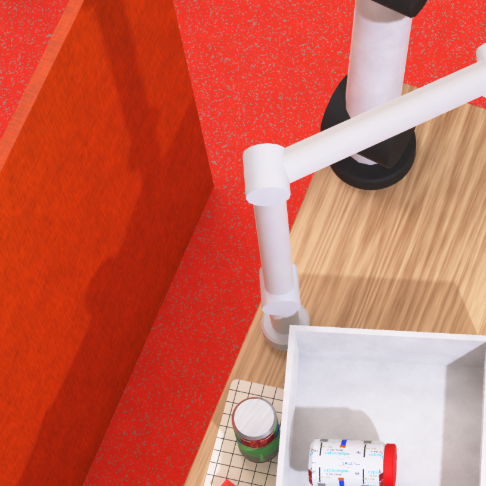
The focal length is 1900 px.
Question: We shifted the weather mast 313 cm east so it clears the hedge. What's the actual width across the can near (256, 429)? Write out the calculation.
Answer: Distance from the camera ≈ 274.3 cm
Opposite edges: (235, 435), (278, 424)
Apparent size = √((278 − 235)² + (435 − 424)²) = 44 px
Actual size = distance from the camera × apparent size ÷ focal length = 274.3 × 44 ÷ 1900 = 6.4 cm
